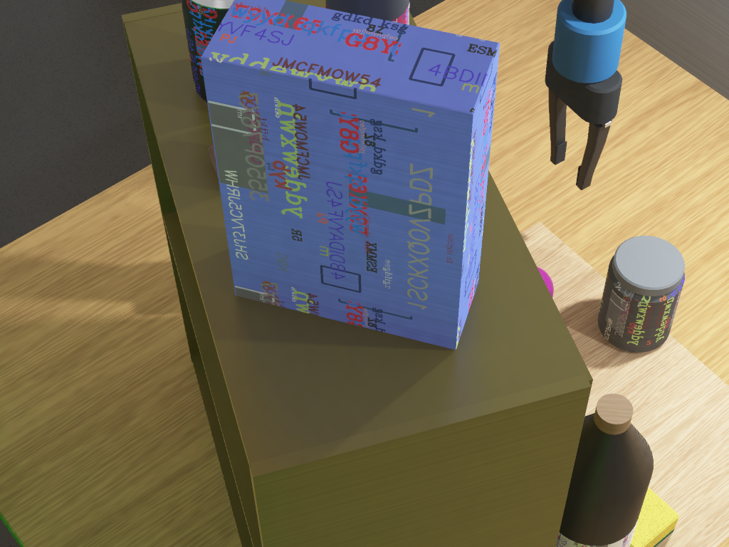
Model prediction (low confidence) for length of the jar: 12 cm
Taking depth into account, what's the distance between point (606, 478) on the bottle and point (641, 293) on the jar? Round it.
It comes to 35 cm.
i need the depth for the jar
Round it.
I'd estimate 139 cm.
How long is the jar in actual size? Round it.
Roughly 13 cm.
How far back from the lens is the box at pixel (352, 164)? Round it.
Somewhere near 77 cm.
